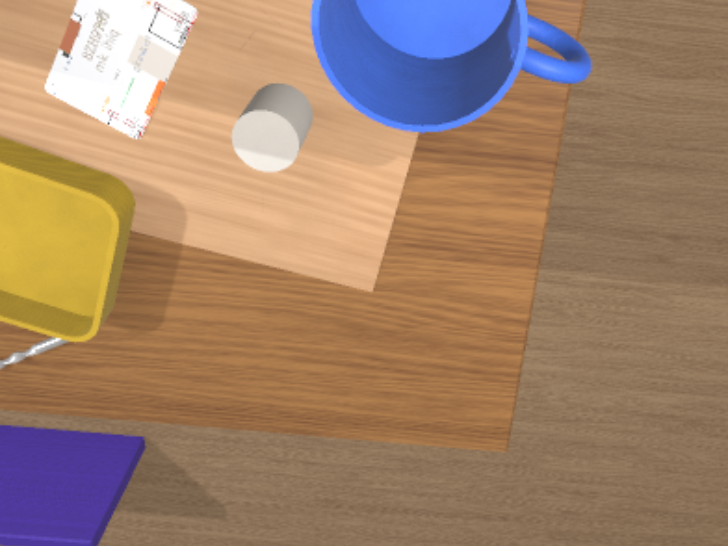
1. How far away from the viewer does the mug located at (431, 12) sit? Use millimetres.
409mm
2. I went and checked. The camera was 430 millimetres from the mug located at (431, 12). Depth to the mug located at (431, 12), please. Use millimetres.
430mm
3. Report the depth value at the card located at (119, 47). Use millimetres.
469mm
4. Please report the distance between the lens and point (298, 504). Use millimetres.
1912mm
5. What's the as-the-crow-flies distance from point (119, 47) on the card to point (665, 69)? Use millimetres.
1021mm
